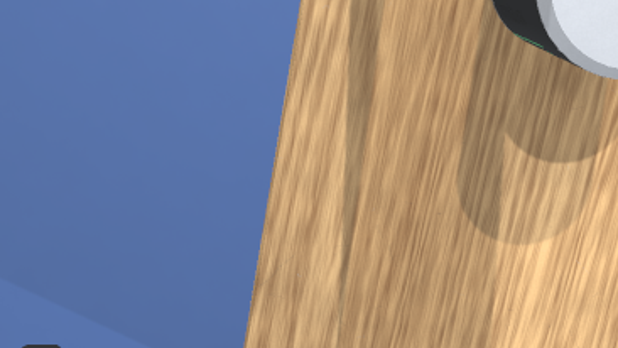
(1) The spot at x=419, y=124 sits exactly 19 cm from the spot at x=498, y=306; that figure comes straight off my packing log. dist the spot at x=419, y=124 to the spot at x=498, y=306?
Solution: 19 cm.
